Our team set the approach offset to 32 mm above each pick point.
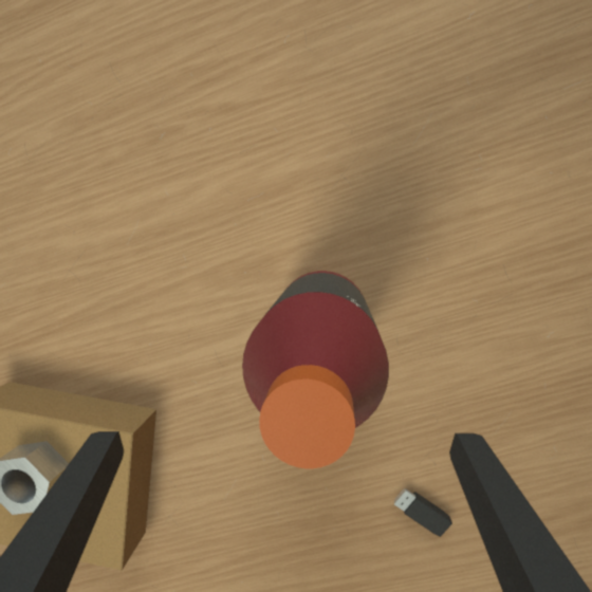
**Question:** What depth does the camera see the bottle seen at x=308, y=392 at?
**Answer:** 123 mm, roughly.

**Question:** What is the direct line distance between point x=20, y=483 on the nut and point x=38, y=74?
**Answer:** approx 281 mm

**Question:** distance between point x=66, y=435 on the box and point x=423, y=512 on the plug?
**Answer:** Estimated: 258 mm.

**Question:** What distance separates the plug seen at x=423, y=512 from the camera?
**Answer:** Depth: 290 mm.

